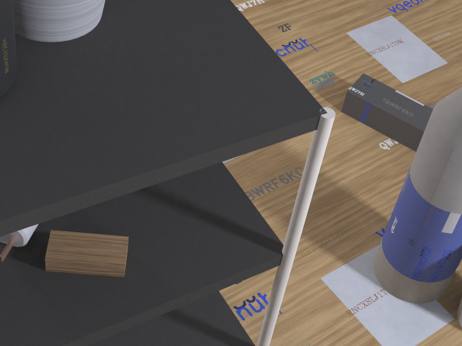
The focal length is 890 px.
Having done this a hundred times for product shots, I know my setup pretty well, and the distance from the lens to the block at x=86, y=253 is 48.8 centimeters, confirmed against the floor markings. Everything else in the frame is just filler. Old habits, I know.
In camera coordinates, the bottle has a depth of 70.9 centimeters.
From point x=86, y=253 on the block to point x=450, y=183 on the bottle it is 32.5 centimeters.
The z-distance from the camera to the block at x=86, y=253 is 48.8 centimeters.
